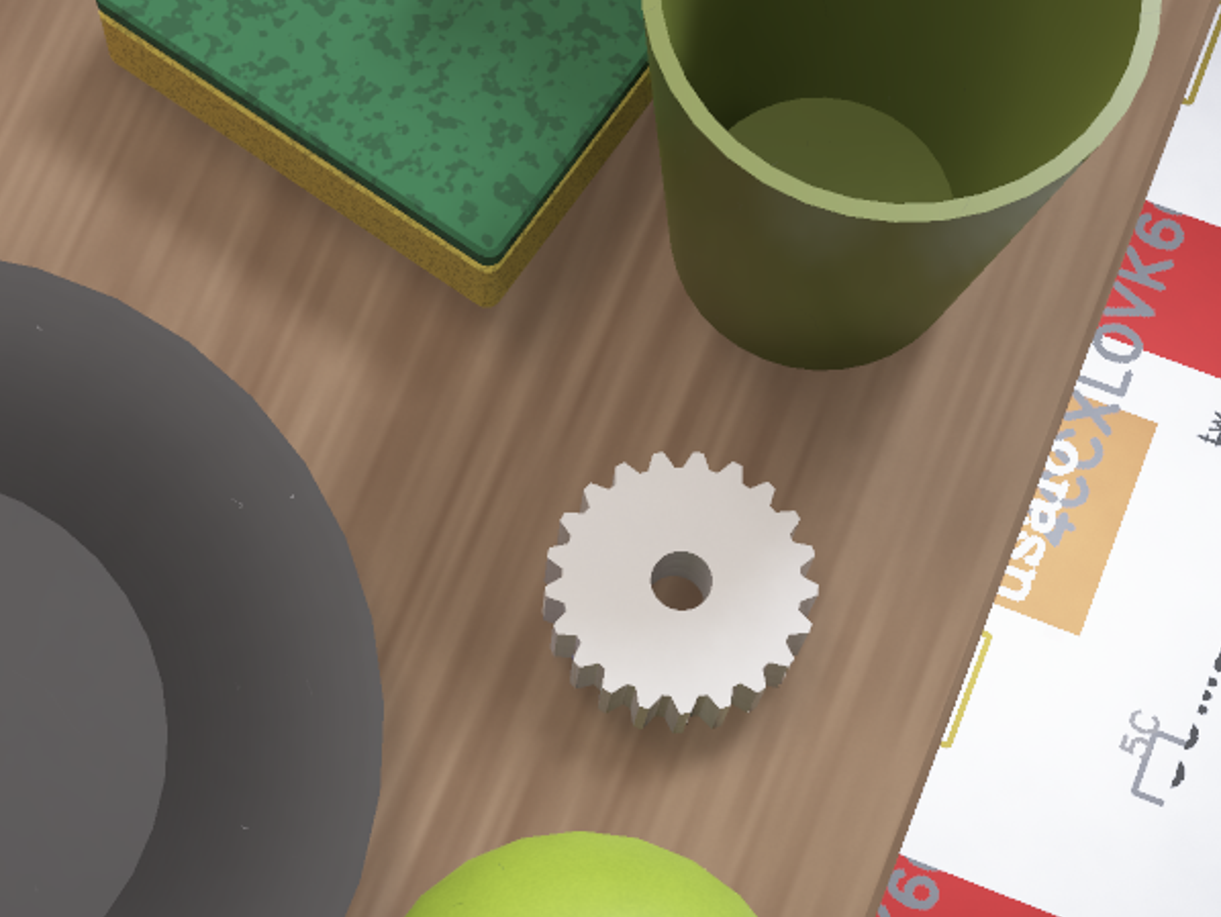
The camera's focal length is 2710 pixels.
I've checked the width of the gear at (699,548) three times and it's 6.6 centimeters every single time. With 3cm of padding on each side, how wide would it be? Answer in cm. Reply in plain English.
Going by the figure you gave, it's 12.6cm.

